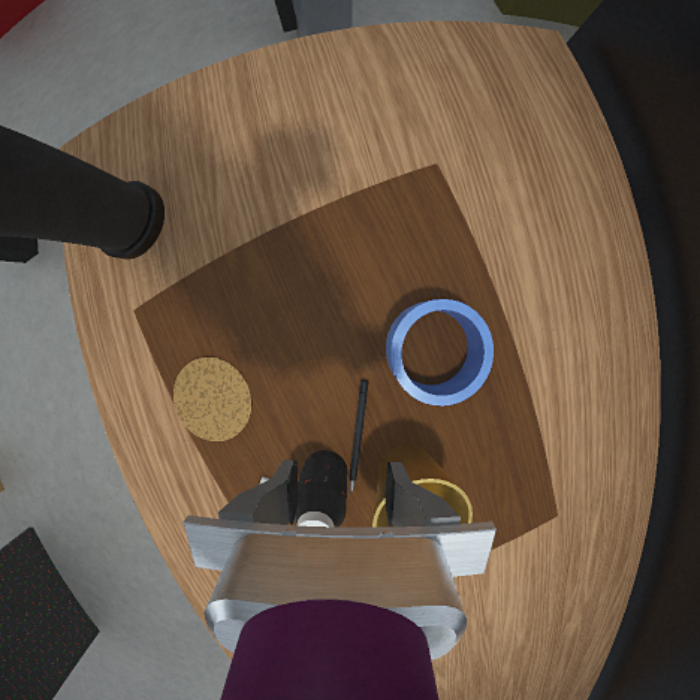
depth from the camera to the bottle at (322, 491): 27 centimeters.
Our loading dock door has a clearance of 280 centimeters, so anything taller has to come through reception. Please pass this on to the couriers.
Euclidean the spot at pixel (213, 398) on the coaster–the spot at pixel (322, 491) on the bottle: 16 centimeters.
